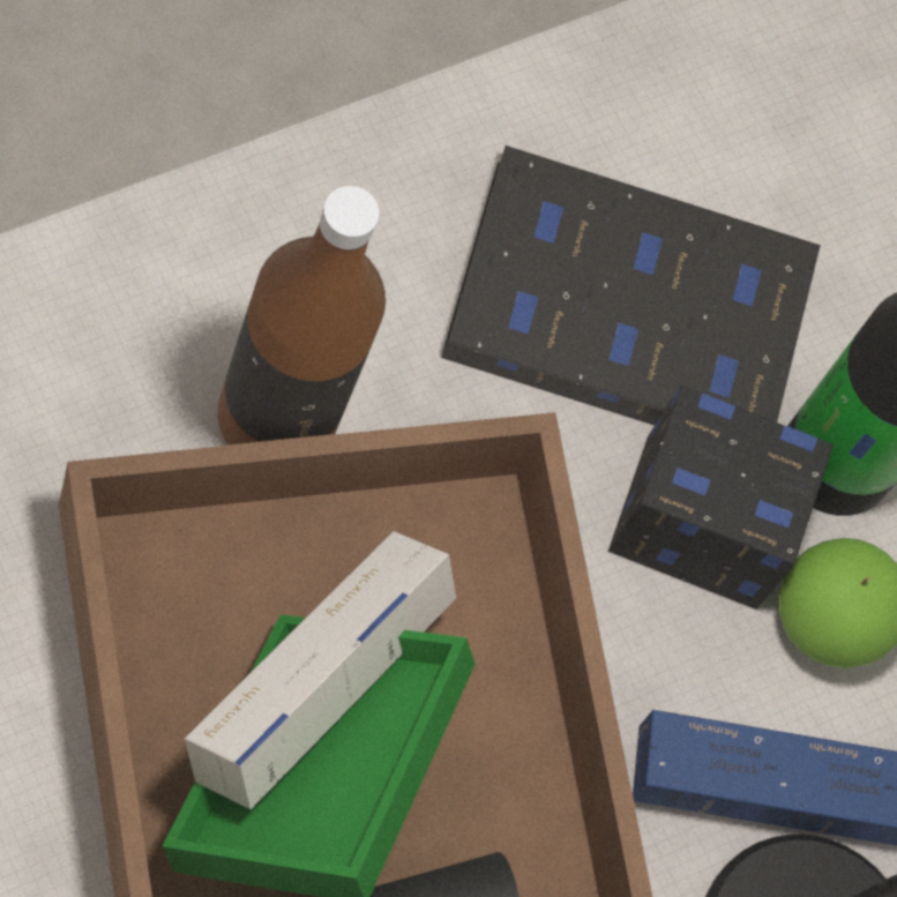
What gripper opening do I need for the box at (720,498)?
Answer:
0.11m
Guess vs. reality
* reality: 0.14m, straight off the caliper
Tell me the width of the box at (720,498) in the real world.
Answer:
0.14m
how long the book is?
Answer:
0.27m
